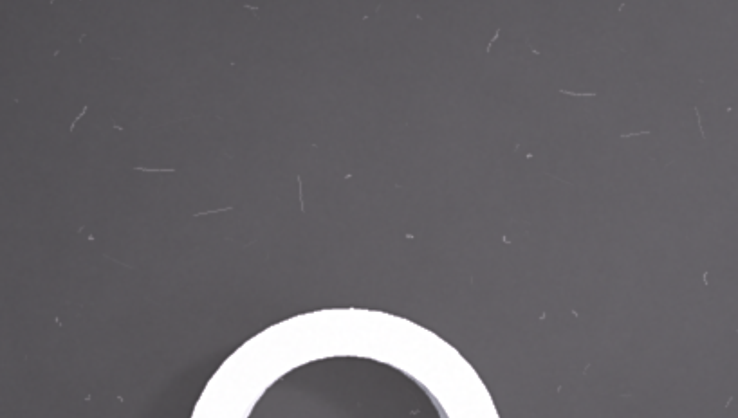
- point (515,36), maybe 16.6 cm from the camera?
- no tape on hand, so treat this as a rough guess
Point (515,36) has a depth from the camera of 26.9 cm.
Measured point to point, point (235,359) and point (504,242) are 10.8 cm apart.
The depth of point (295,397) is 23.3 cm.
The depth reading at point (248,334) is 23.7 cm.
